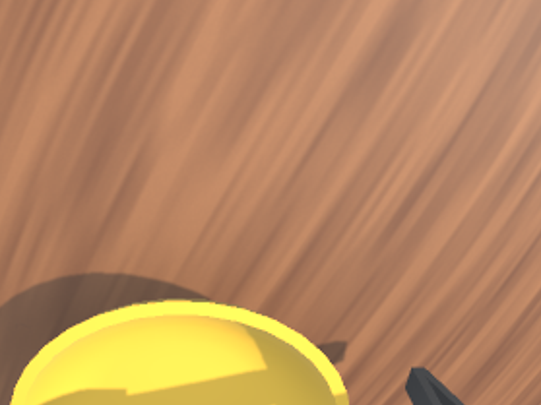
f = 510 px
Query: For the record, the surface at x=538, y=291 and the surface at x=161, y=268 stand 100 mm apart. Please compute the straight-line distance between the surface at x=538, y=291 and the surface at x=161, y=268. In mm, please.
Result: 100
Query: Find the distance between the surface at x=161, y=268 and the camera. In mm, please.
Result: 107
